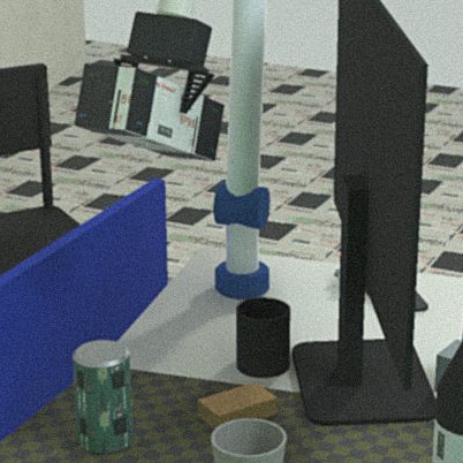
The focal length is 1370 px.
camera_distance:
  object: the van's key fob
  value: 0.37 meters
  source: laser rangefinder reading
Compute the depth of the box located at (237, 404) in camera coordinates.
1.69 meters
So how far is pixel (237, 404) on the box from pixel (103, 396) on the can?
0.18 meters
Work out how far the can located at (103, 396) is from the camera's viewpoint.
1.59 meters
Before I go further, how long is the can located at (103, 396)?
0.13 meters
